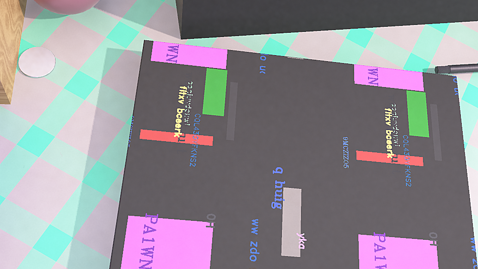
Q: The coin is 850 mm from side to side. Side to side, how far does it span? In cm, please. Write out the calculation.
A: 850 mm can't be right, so I'll go by the picture.
Depth ≈ 43.4 cm
Edge pixels: (18, 62), (55, 62)
Span in pixels = 55 - 18 = 37 px
Focal length ≈ 650 px
Real span = depth * span in pixels / focal length = 43.4 * 37 / 650 = 2.5 cm
